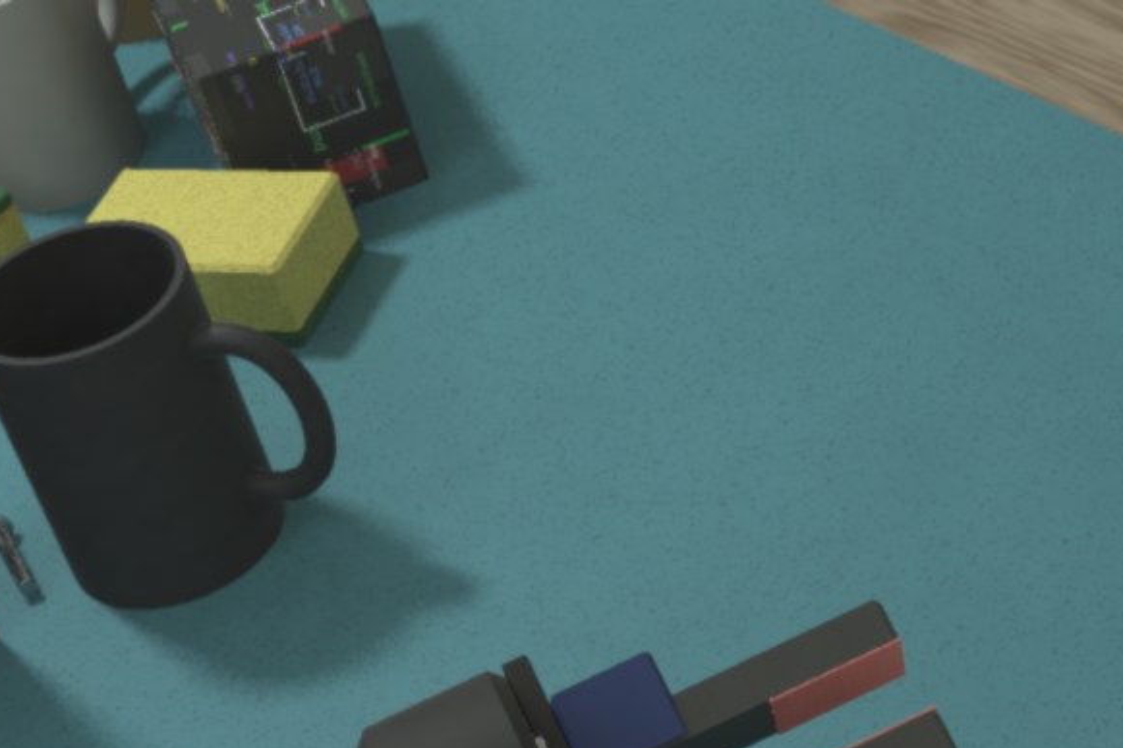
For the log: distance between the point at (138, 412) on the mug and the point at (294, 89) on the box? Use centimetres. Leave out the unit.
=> 20.4
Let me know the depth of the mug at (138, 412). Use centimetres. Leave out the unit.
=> 97.5
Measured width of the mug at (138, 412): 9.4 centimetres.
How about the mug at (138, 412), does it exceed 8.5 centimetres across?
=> yes
